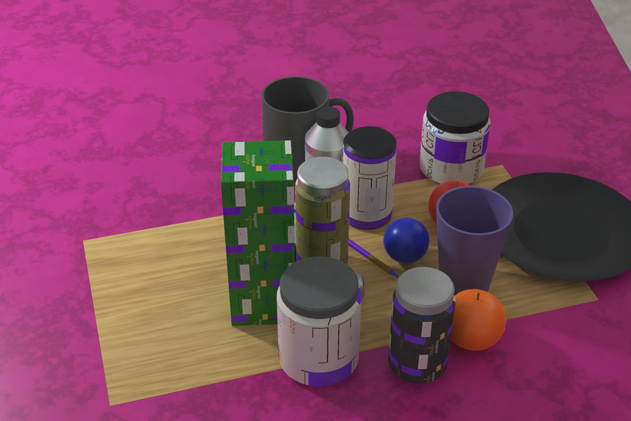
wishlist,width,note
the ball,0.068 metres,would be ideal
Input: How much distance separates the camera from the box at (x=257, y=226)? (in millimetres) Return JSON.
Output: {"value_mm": 1052}
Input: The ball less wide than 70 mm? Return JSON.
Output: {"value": true}
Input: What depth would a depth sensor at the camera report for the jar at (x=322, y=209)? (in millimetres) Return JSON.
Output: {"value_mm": 1124}
